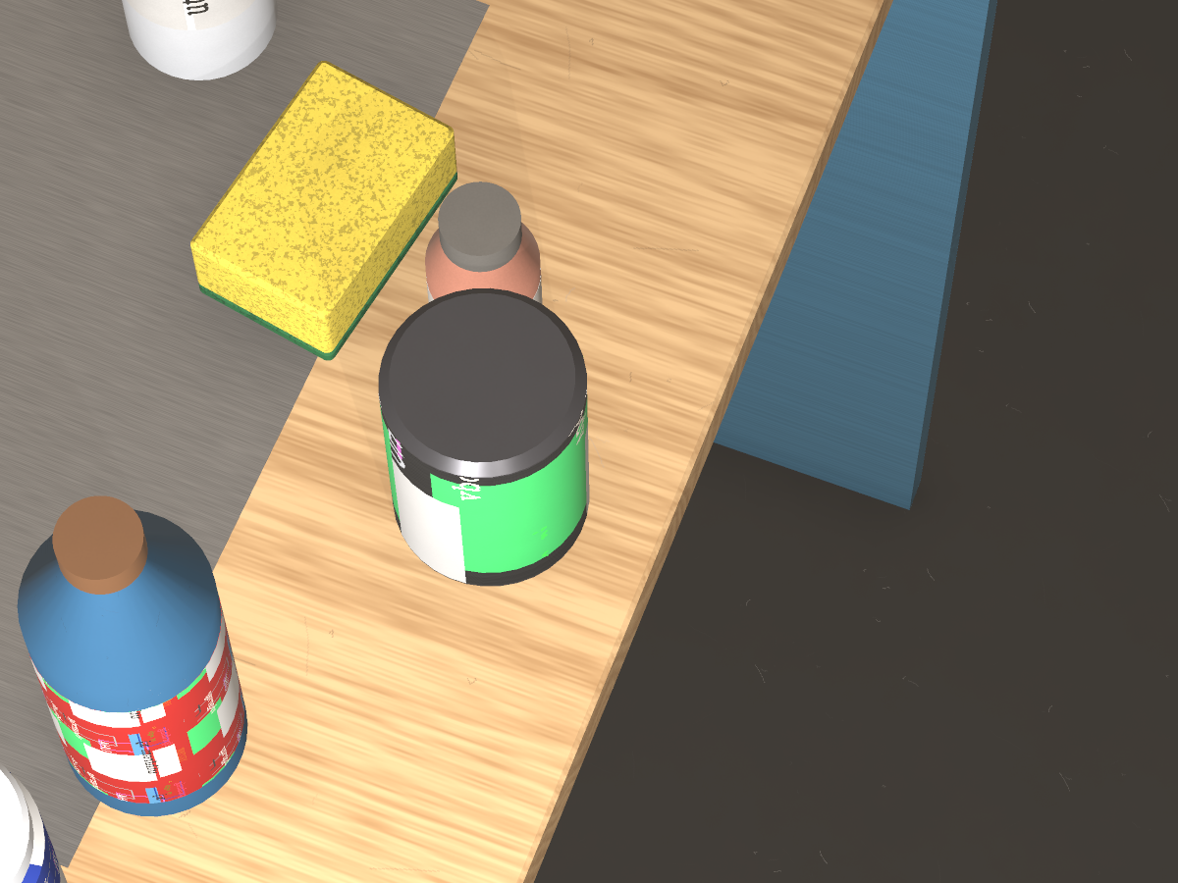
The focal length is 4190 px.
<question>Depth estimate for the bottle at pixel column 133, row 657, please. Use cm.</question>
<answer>141 centimeters</answer>
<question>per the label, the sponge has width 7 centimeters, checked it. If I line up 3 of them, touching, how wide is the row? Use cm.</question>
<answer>21 centimeters</answer>
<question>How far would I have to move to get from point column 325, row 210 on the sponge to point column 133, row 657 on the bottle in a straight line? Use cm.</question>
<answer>24 centimeters</answer>
